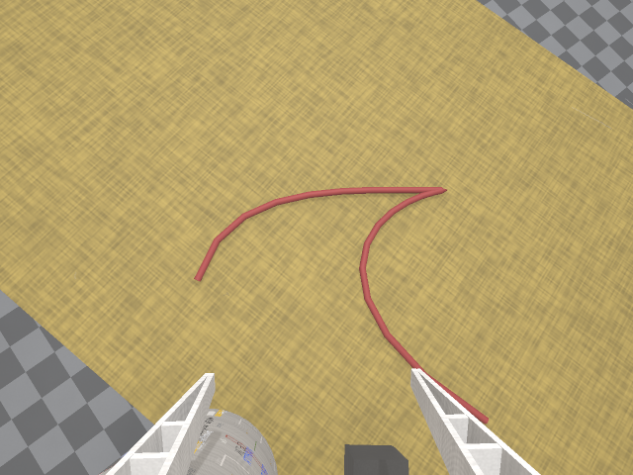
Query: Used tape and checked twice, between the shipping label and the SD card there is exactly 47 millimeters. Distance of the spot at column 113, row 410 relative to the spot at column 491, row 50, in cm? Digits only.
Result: 33.1
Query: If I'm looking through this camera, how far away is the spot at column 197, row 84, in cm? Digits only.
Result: 25.1
